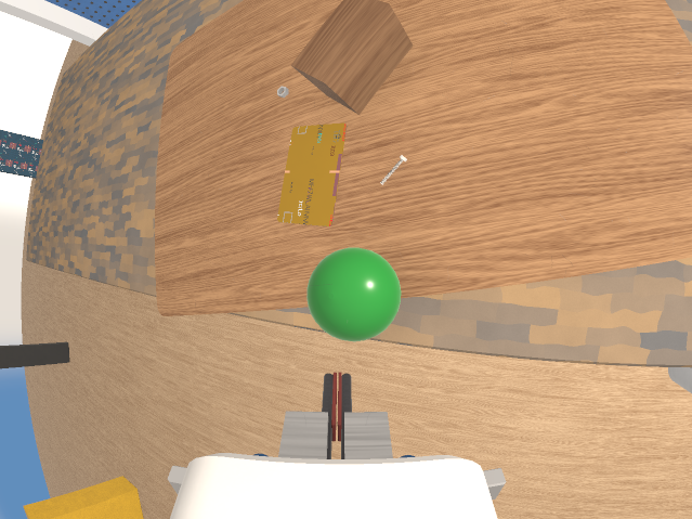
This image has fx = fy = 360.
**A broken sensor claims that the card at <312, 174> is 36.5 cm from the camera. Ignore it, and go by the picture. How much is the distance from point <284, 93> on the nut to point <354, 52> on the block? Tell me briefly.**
Straight-line distance, point <284, 93> on the nut to point <354, 52> on the block: 10.6 cm.

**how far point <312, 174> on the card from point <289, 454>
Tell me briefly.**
The direct distance between point <312, 174> on the card and point <289, 454> works out to 23.2 cm.

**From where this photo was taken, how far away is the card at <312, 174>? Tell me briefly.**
The range from the camera to the card at <312, 174> is 28.5 cm.

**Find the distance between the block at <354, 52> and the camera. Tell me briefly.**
Measured from the camera, the block at <354, 52> is 21.7 cm away.

